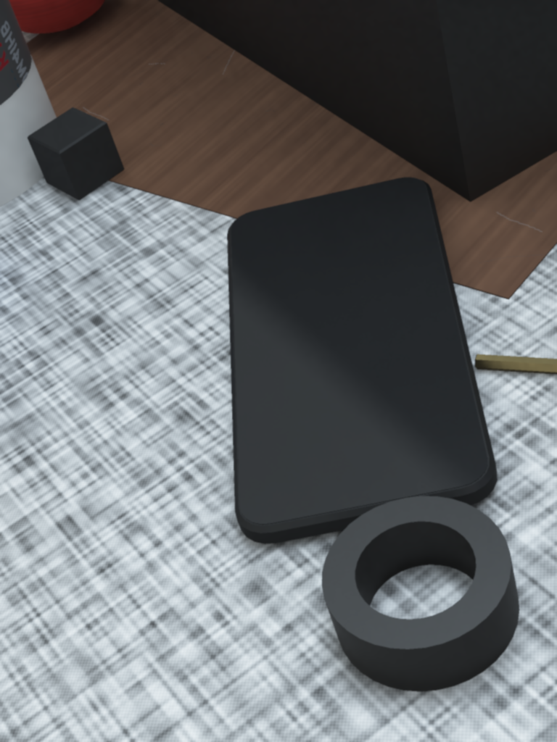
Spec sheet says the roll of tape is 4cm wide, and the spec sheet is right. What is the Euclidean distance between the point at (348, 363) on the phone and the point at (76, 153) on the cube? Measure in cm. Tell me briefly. It comes to 14.7cm.
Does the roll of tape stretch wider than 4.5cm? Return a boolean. False
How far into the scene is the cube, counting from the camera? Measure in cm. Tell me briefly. The depth is 44.5cm.
